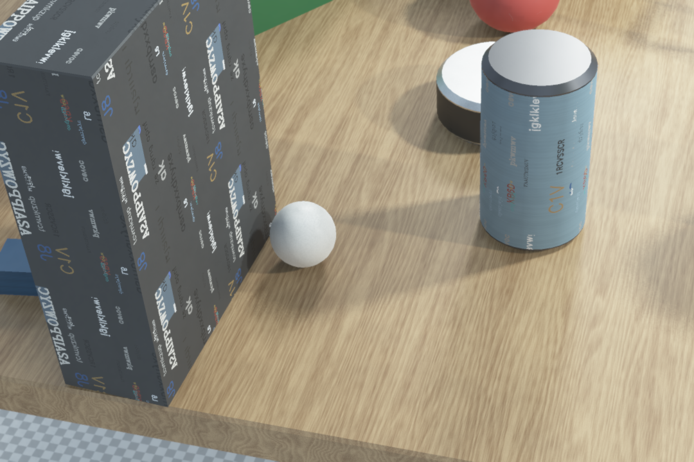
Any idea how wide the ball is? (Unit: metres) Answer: 0.039
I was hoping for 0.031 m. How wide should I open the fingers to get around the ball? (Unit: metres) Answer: 0.039
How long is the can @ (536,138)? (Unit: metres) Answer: 0.133
